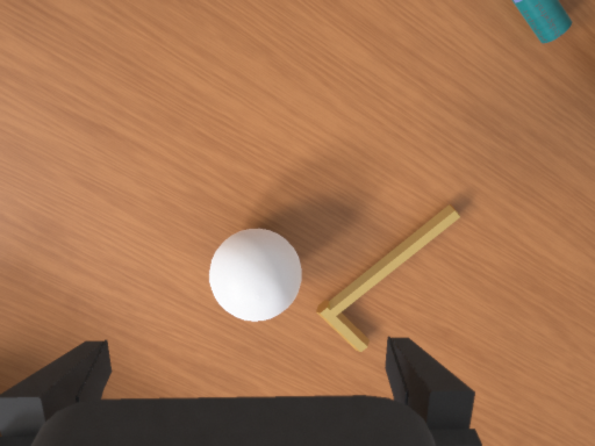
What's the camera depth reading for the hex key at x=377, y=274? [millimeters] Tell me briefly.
Looks like 274 millimeters.
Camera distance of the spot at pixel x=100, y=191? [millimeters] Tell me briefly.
Around 255 millimeters.
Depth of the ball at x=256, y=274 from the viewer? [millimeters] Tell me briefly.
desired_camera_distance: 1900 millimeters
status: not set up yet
233 millimeters from the camera.
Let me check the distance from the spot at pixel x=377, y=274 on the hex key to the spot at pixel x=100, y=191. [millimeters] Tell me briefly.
It comes to 140 millimeters.
